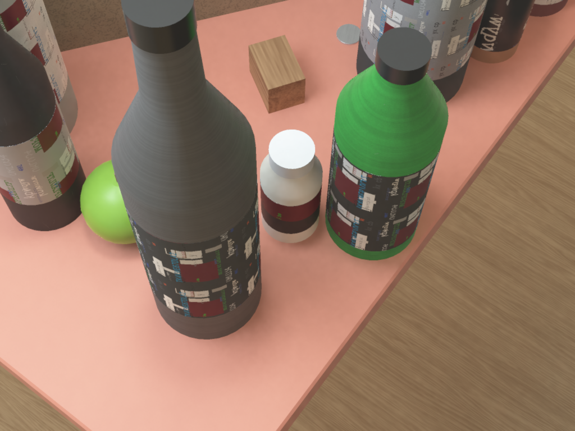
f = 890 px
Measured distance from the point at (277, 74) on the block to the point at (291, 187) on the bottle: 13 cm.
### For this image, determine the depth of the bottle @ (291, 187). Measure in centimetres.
58

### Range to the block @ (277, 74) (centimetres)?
67.5

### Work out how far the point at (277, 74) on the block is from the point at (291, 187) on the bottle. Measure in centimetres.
13

